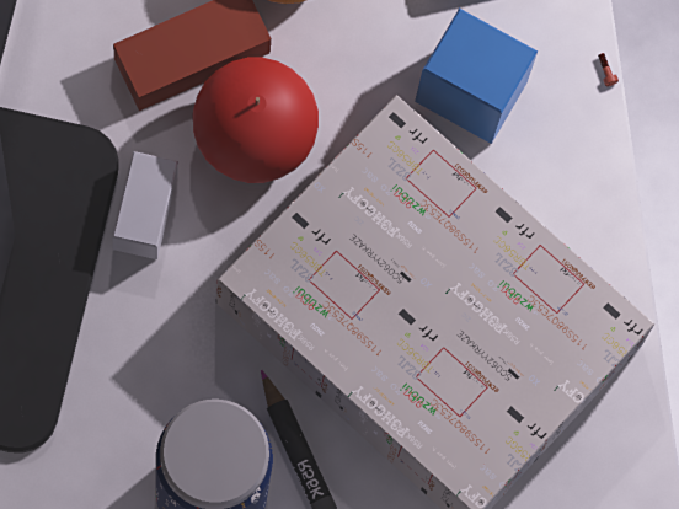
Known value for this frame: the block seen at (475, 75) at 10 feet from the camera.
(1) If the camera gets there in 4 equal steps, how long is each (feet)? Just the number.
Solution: 2.5
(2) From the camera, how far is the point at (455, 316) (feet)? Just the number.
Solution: 9.9
